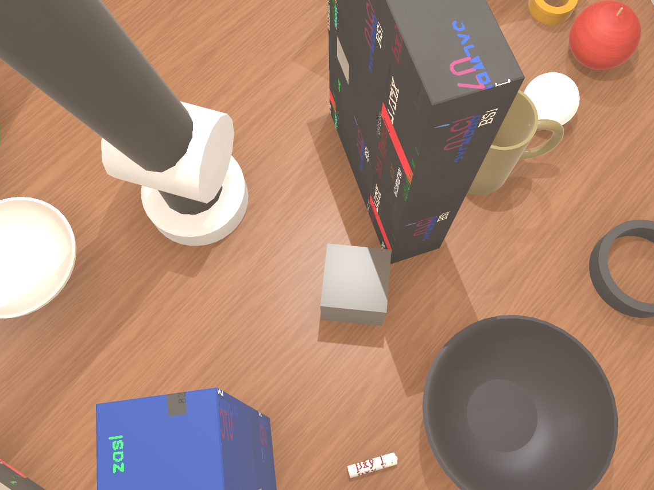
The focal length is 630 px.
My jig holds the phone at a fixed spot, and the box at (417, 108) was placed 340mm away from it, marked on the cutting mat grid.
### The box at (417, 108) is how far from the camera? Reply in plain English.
You said it's 340mm.

